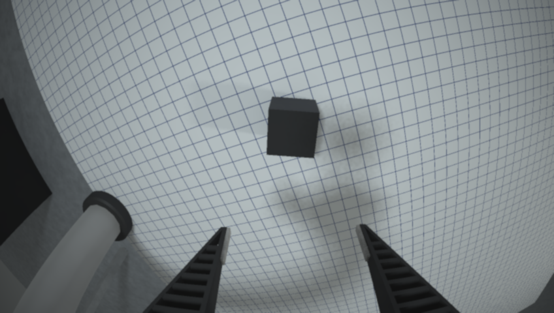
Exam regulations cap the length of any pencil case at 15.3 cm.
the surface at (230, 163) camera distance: 30.5 cm
